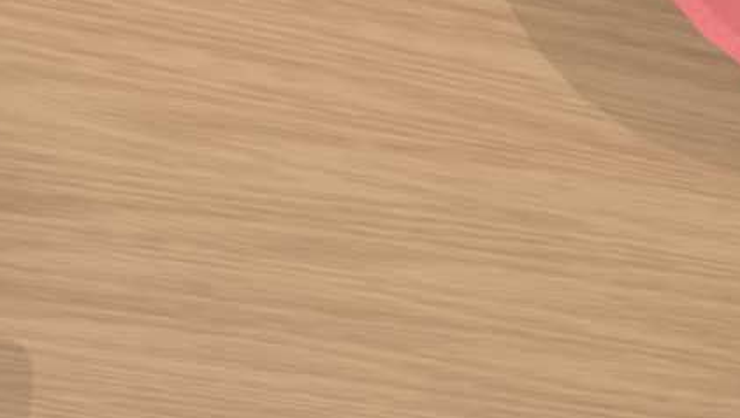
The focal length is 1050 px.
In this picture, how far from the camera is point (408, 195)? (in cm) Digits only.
21.2
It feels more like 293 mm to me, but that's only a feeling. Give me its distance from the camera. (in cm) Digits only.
21.2
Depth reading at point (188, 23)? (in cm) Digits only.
18.4
